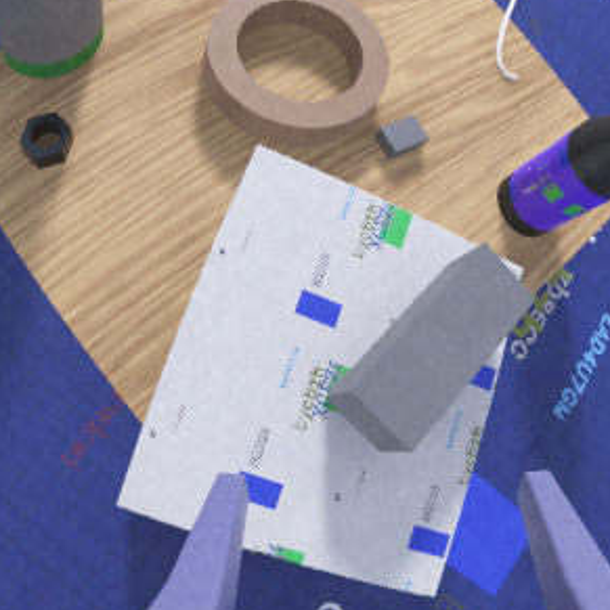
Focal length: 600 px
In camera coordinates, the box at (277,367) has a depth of 21.7 cm.
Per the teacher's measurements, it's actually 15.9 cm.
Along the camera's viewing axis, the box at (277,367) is 15.9 cm out.
